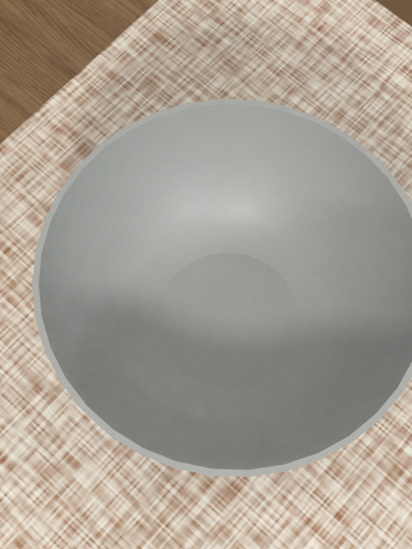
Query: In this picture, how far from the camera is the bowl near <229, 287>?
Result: It's roughly 0.51 meters from the lens.
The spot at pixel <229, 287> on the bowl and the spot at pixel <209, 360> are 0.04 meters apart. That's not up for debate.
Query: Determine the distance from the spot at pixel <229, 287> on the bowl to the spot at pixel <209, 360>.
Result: I'll go with the given 0.04 meters.
